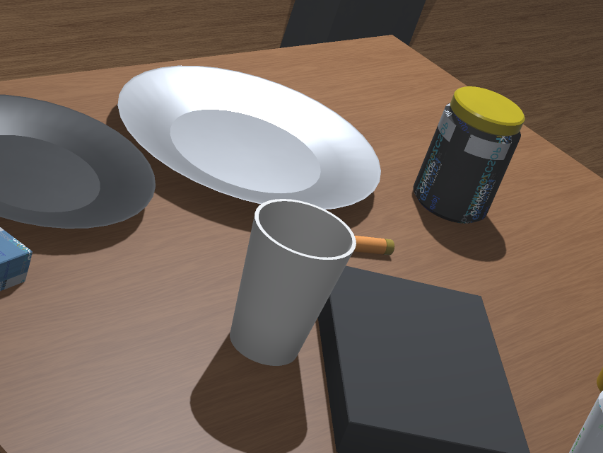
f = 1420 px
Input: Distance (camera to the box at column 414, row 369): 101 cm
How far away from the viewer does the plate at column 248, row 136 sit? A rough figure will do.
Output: 129 cm.
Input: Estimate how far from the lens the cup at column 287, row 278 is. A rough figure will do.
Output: 96 cm from the camera.
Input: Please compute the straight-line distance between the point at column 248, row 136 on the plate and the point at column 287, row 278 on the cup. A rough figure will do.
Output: 35 cm
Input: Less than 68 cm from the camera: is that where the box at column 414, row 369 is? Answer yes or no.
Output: No
